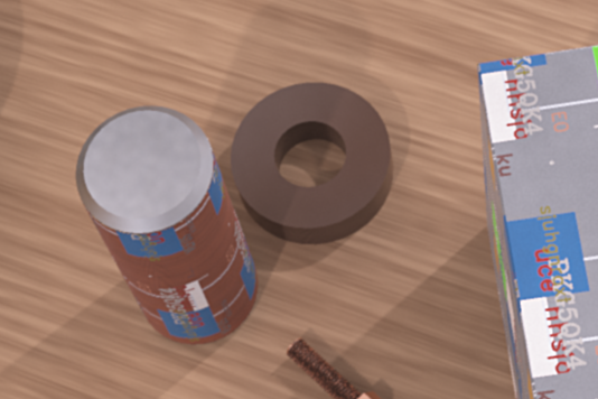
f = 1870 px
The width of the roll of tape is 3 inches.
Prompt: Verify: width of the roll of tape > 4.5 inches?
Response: No

